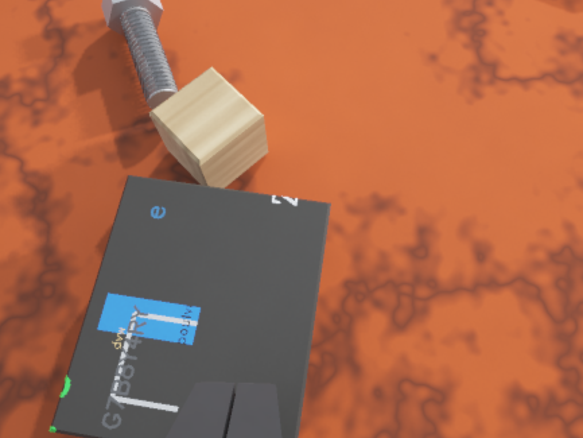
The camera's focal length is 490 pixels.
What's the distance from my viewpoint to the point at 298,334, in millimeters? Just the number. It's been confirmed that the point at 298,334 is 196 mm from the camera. 196
